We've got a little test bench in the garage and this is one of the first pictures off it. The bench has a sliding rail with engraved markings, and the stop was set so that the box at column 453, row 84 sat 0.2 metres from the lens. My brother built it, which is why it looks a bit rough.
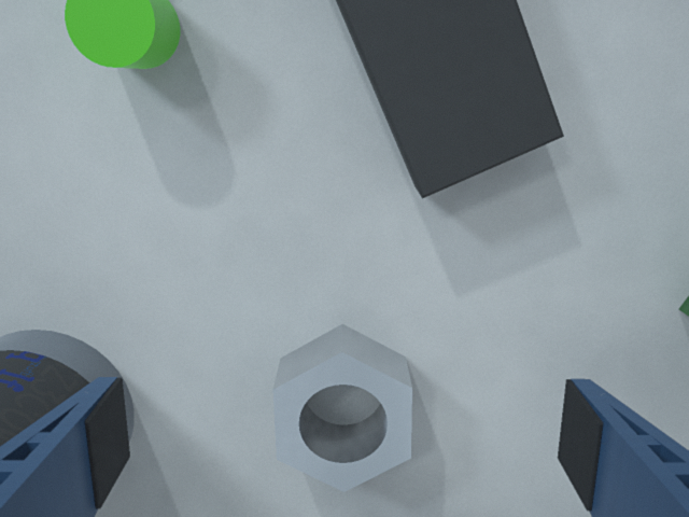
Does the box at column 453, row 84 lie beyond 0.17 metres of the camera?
Yep

